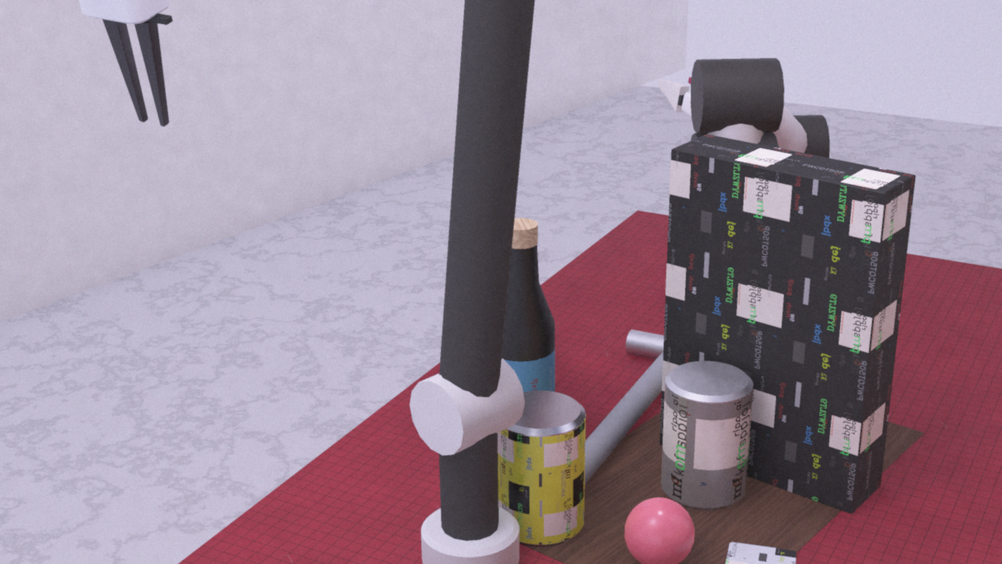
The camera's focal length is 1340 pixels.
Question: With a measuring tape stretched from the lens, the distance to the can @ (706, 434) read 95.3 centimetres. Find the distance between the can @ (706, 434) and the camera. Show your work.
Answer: Depth = 95.3 cm (from the question)
Answer: 95.3 cm
